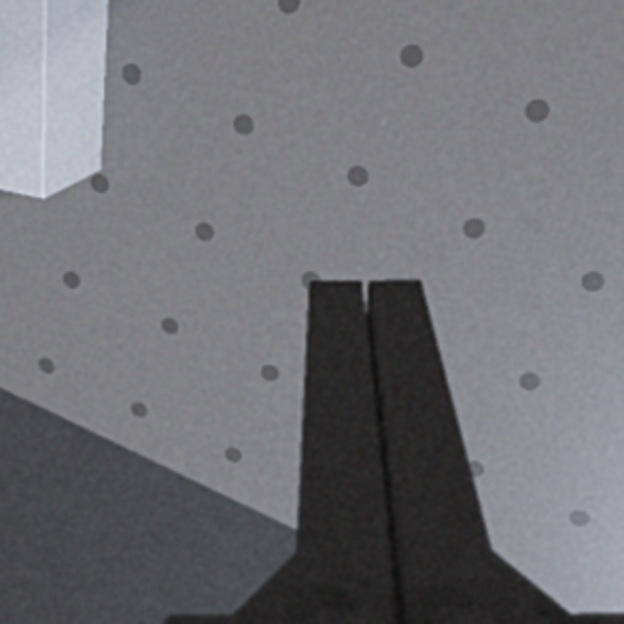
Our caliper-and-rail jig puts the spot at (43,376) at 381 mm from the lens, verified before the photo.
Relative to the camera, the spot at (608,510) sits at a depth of 349 mm.
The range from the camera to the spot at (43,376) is 381 mm.
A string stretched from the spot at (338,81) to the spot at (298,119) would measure 23 mm.
